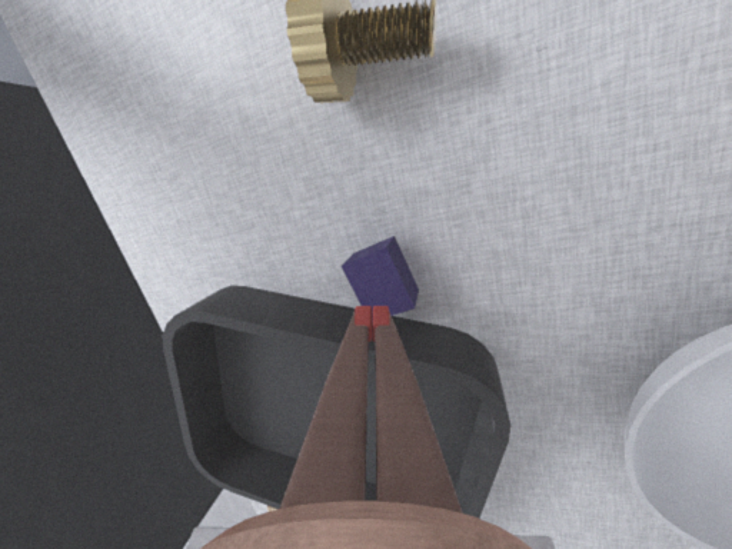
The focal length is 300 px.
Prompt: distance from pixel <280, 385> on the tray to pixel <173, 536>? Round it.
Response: 54 cm

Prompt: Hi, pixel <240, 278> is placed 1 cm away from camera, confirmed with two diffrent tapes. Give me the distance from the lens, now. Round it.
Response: I think there's been a mix-up: it looks like 23 cm, not 1 cm.

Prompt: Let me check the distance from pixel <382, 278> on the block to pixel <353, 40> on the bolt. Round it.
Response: 11 cm

